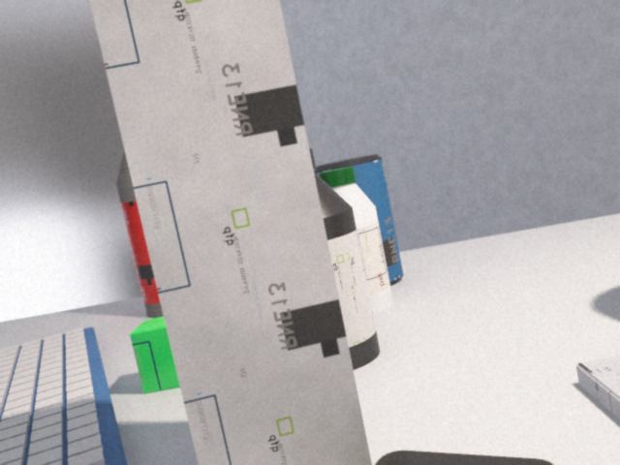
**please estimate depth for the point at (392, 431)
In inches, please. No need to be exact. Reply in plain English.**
The range from the camera to the point at (392, 431) is 12 inches.

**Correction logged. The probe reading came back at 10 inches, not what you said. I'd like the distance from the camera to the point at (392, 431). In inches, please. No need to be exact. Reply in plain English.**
Seen from the camera, the point at (392, 431) lies at a depth of 10 inches.

